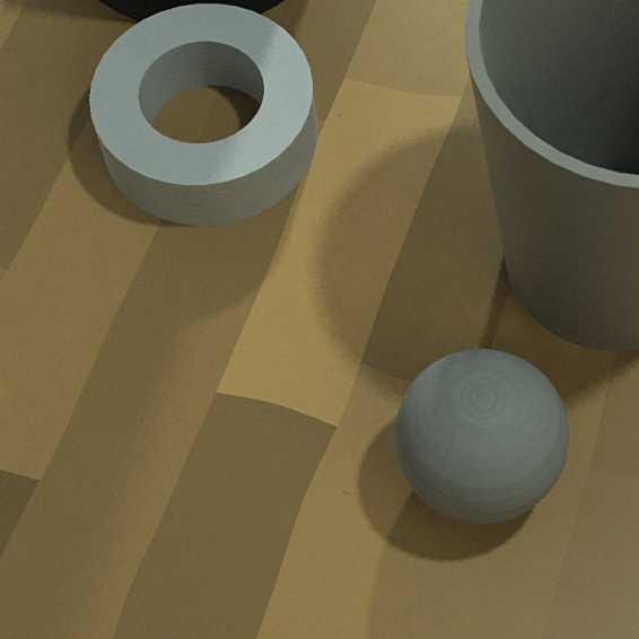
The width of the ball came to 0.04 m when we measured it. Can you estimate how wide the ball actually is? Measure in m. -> 0.04 m
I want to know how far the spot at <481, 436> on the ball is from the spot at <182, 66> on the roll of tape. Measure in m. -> Approx. 0.15 m
